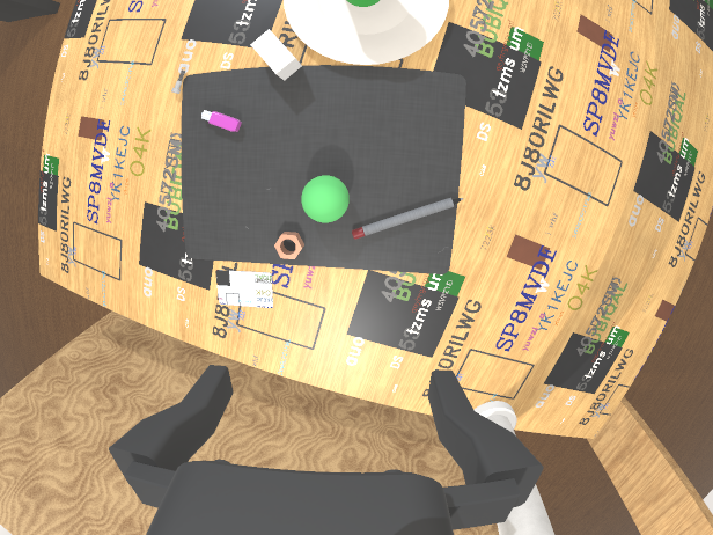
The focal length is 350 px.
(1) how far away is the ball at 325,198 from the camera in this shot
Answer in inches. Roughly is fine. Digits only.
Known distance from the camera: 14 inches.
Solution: 14
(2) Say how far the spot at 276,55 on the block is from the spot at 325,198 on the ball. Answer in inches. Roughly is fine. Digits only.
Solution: 7
